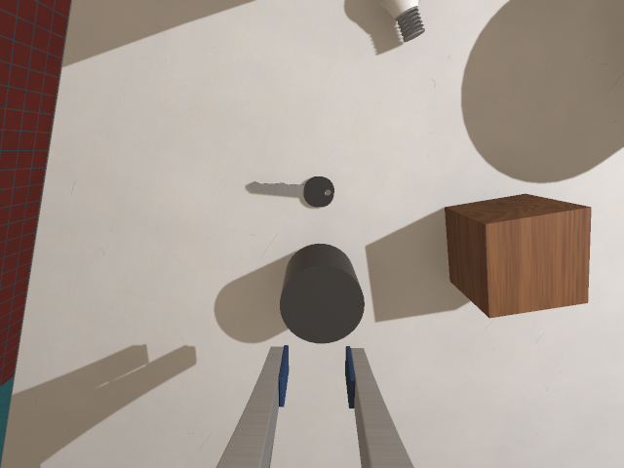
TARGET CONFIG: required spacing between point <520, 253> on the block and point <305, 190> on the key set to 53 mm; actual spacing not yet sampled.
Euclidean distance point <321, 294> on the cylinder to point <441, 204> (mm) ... 96
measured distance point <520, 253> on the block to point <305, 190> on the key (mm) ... 118
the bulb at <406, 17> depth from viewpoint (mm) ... 171
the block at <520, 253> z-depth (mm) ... 165
